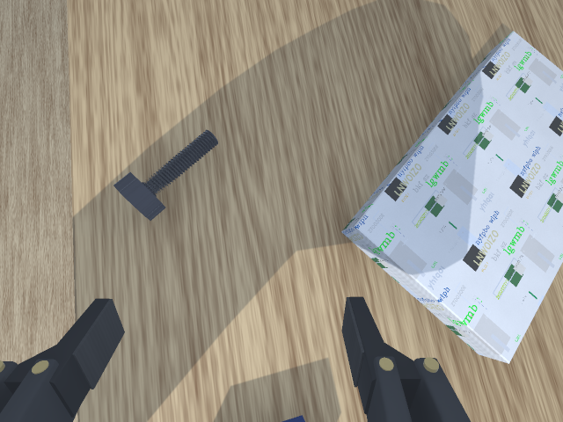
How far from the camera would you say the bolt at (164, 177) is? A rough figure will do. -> 0.18 m
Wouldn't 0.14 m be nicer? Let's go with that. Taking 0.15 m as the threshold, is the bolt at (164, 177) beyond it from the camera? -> yes
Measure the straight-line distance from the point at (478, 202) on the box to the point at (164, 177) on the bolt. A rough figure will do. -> 0.2 m
